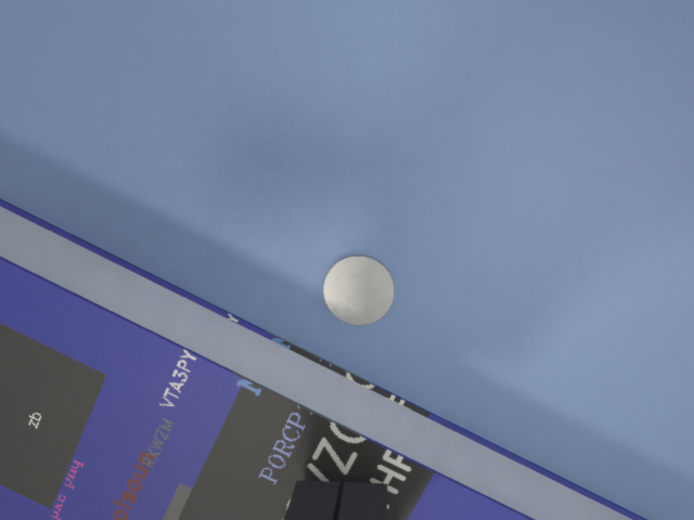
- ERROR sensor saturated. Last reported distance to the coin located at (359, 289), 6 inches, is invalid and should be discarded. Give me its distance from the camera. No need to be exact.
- Around 5 inches
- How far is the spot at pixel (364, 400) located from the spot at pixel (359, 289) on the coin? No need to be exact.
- Around 1 inch
